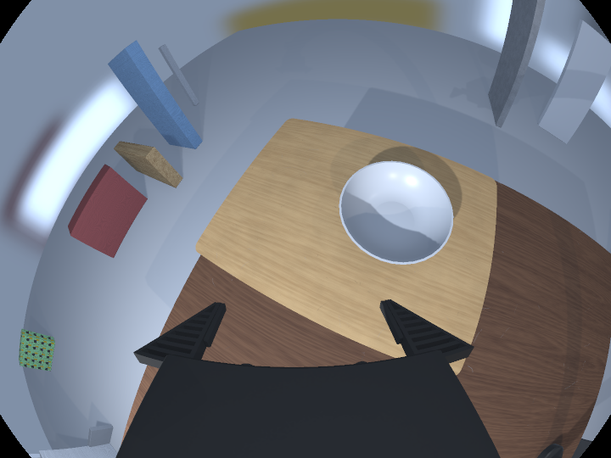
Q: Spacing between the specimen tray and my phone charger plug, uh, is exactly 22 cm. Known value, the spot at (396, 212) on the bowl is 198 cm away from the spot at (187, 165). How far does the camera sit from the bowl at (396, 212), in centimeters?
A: 39 cm
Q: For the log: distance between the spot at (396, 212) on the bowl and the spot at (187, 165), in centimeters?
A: 198 cm
